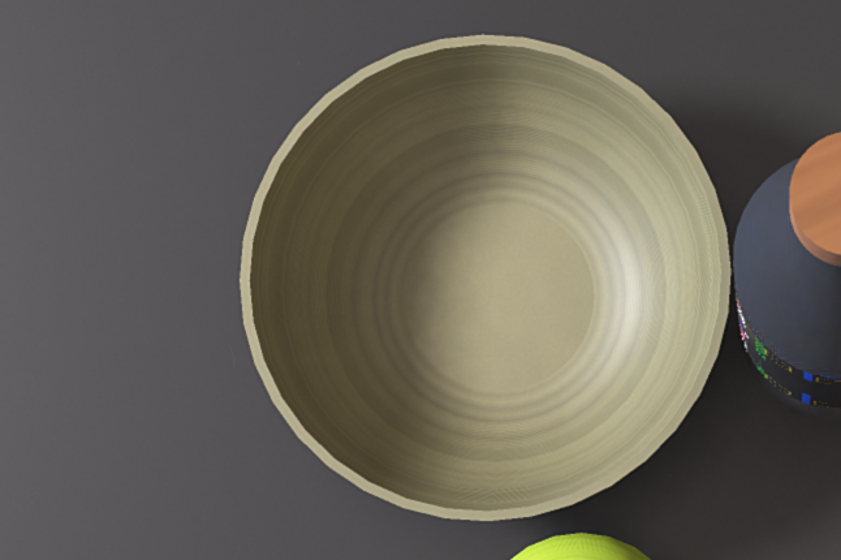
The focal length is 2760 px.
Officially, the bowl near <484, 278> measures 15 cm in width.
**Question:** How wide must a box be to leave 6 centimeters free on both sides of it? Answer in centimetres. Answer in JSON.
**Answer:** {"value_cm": 27}

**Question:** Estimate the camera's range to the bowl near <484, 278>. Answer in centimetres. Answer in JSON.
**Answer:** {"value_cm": 89.2}

